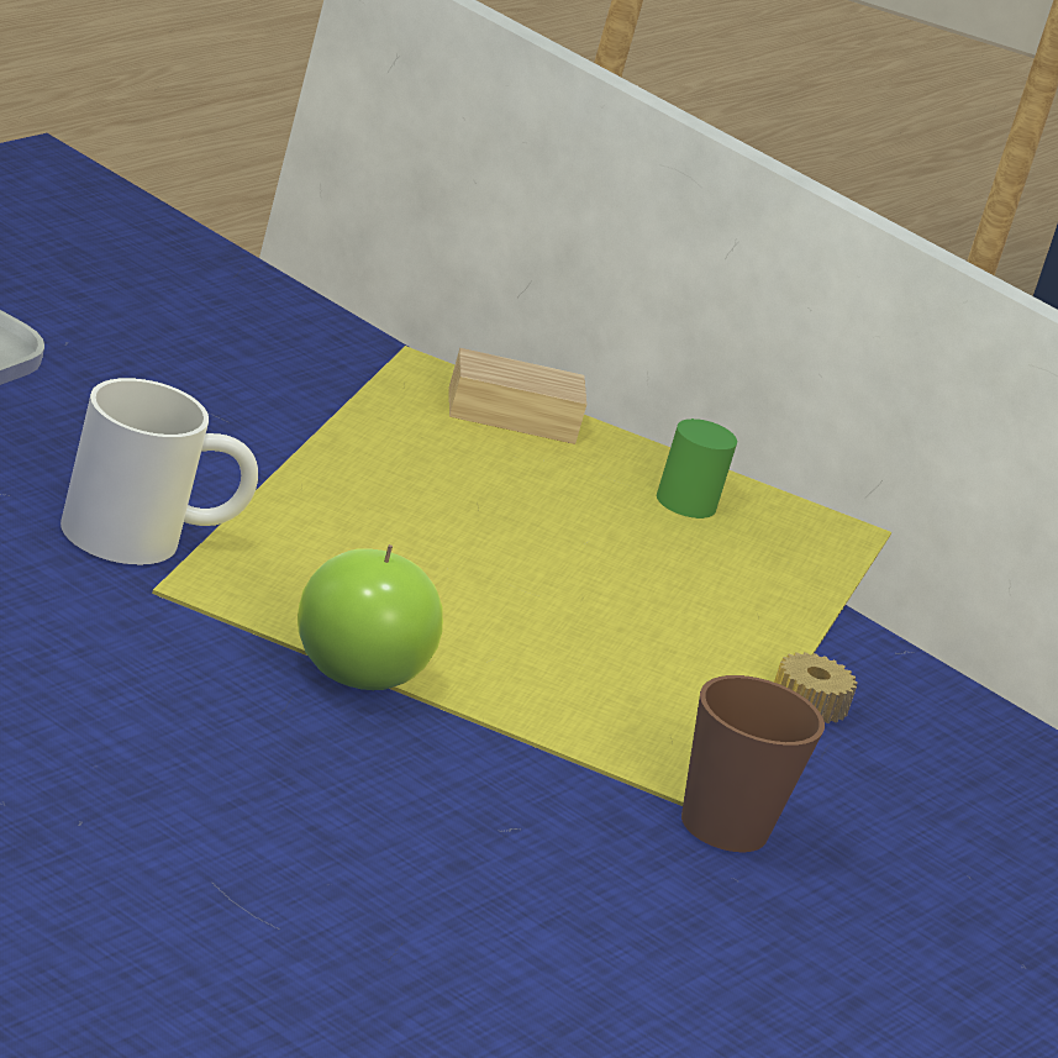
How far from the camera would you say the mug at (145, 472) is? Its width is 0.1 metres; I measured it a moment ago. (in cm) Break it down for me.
Actual span = 10.0 cm (as stated)
Endpoints: (77, 458), (251, 499)
Apparent span = √((251 − 77)² + (499 − 458)²) = 179 px
Focal length ≈ 4290 px
Depth = focal length × actual span ÷ apparent span = 4290 × 10.0 ÷ 179 = 239.7 cm
